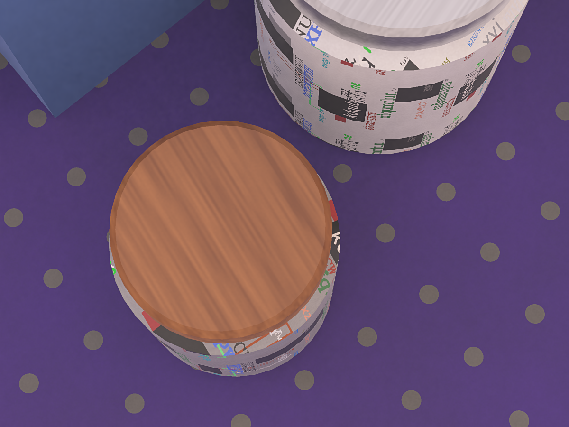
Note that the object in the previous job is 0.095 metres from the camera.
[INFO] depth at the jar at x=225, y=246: 0.359 metres
